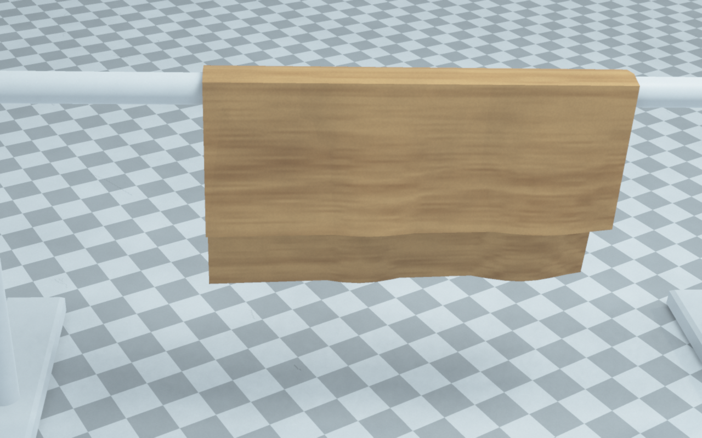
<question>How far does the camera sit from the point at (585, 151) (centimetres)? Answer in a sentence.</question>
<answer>The camera is separated from the point at (585, 151) by 42.7 cm.</answer>
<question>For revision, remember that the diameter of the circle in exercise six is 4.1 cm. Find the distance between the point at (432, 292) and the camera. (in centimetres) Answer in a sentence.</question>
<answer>In camera coordinates, the point at (432, 292) has a depth of 58.7 cm.</answer>
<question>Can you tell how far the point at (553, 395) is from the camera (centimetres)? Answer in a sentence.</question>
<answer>The point at (553, 395) has a depth from the camera of 51.6 cm.</answer>
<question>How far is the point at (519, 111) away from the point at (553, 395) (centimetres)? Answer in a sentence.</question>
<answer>A string stretched from the point at (519, 111) to the point at (553, 395) would measure 16.4 cm.</answer>
